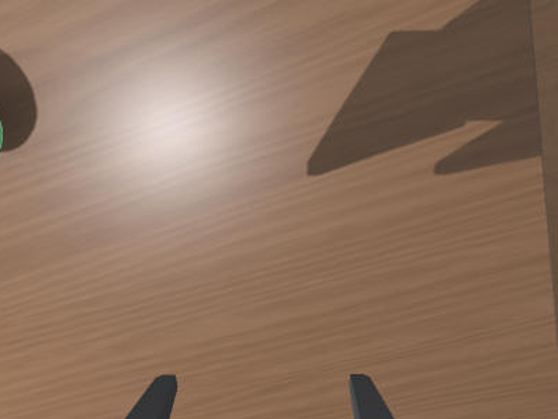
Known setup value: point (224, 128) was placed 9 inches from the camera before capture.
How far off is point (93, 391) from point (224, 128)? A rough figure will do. As the crow flies, point (224, 128) to point (93, 391) is 11 inches.
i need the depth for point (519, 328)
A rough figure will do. The distance from the camera to point (519, 328) is 12 inches.
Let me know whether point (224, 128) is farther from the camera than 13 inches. No.
